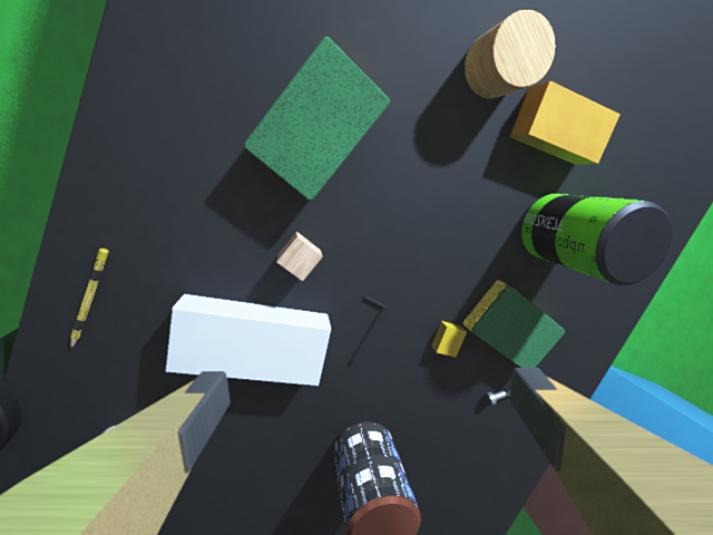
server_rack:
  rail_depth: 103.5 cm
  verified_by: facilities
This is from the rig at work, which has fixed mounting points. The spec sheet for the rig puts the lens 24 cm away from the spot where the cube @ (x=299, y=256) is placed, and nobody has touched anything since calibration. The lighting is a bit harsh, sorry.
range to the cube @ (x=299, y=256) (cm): 24
